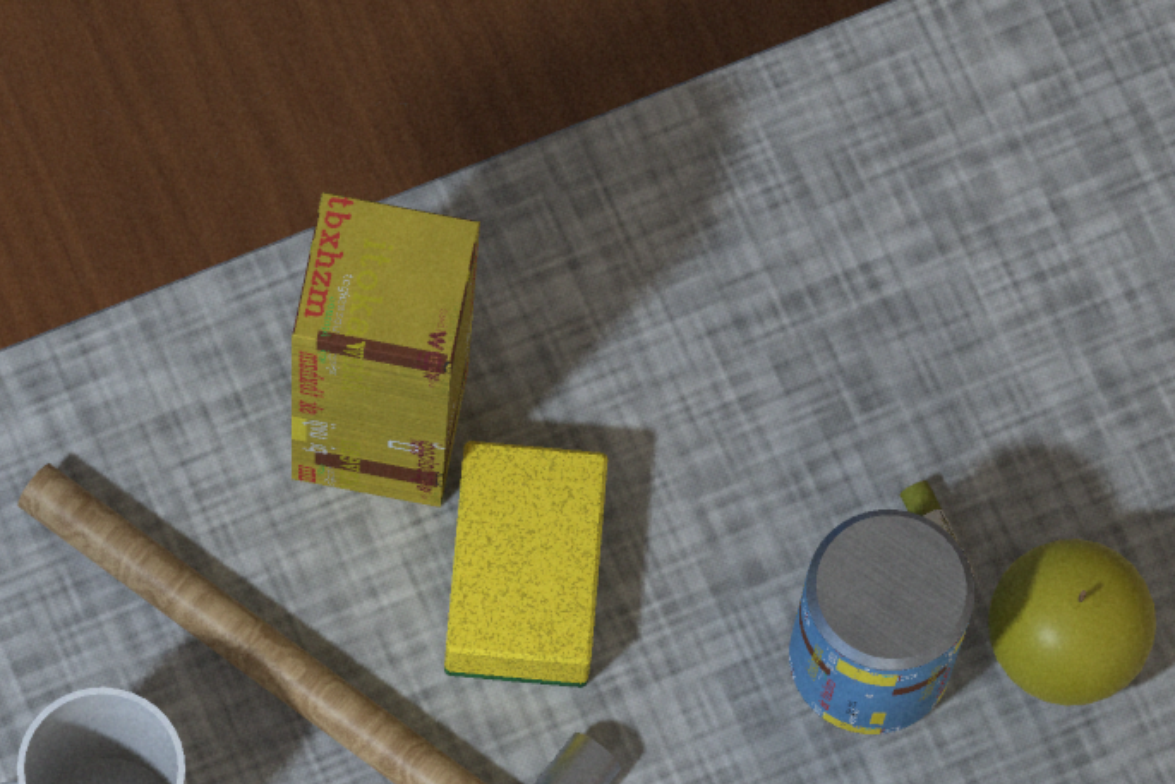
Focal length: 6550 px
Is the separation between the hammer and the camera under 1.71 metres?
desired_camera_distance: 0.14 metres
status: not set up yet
Nope
